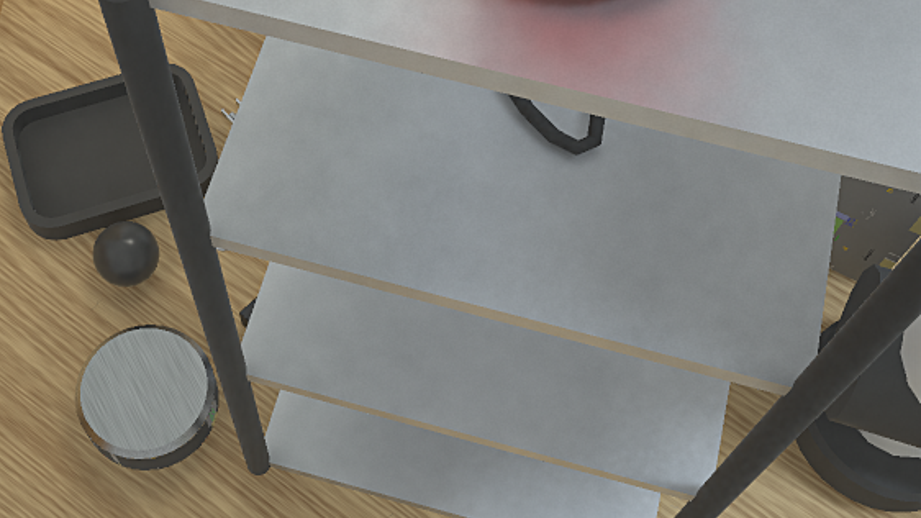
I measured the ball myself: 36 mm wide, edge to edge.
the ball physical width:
36 mm
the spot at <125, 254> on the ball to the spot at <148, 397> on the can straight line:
83 mm
